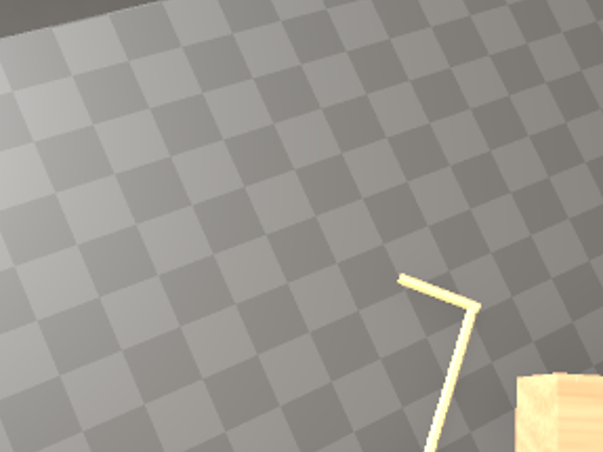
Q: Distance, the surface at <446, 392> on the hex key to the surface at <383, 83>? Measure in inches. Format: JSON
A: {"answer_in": 3.9}
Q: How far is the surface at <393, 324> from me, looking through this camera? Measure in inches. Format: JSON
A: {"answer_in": 7}
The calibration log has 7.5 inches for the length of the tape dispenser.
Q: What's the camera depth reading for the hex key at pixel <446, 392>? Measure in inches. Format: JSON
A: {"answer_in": 6.7}
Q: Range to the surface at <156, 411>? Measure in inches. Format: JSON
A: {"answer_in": 6.6}
